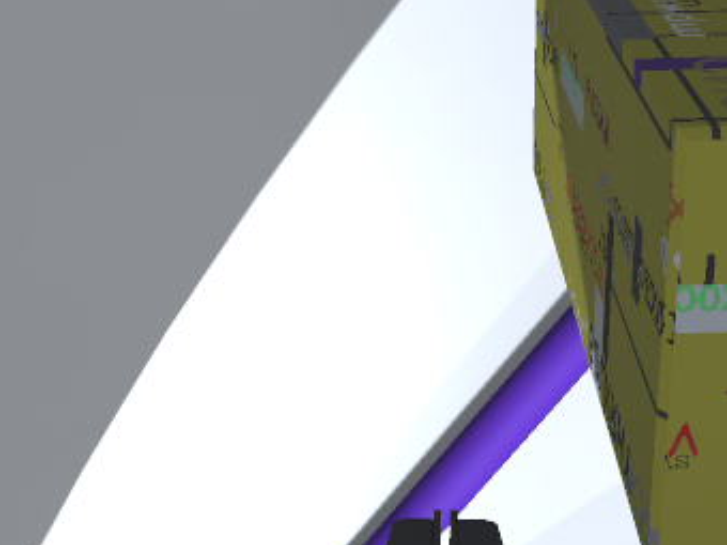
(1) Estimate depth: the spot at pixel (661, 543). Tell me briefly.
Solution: 11 cm.
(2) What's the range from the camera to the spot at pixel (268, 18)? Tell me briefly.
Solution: It's 18.6 cm away.
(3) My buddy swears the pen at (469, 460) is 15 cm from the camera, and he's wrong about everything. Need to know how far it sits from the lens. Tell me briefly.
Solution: 21.1 cm or so.
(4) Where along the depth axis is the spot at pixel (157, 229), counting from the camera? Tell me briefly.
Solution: I'd estimate 20.2 cm.
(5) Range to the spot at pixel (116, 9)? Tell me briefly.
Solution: 18.6 cm or so.
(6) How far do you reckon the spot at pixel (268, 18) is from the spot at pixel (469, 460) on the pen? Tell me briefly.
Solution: 8 cm
